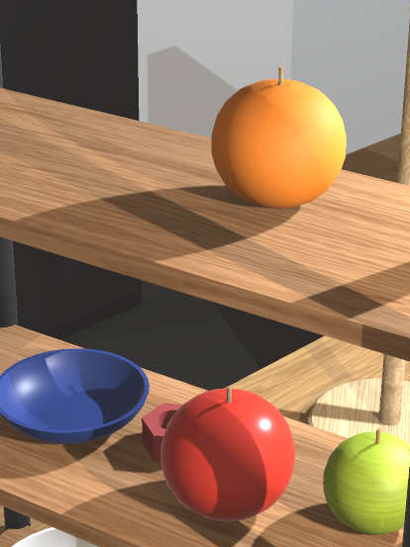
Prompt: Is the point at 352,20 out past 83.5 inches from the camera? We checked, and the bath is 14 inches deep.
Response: Yep.

